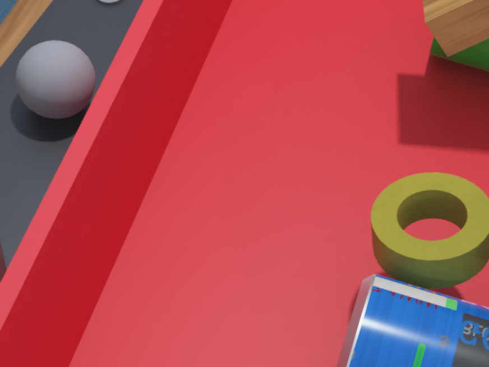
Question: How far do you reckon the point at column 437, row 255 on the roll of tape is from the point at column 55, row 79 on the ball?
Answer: Just about 21.5 centimeters.

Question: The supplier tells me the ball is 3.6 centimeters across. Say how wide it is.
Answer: I'll go with the given 3.6 centimeters.

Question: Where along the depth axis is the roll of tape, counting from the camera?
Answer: Depth: 48.2 centimeters.

